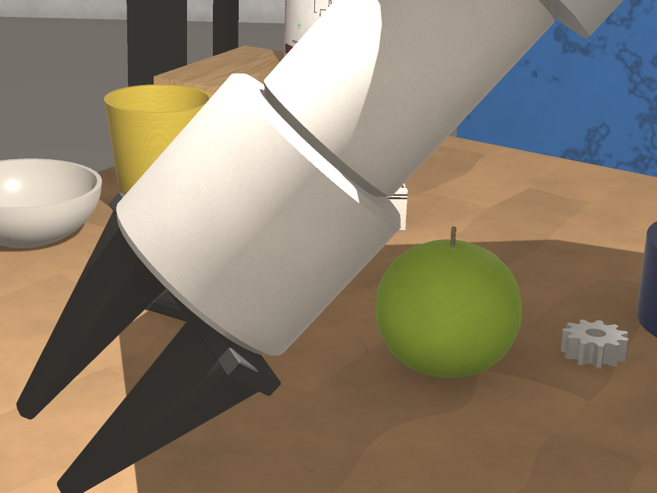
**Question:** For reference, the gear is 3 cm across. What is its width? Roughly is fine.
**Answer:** 3 cm

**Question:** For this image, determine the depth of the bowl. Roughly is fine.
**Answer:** 83 cm

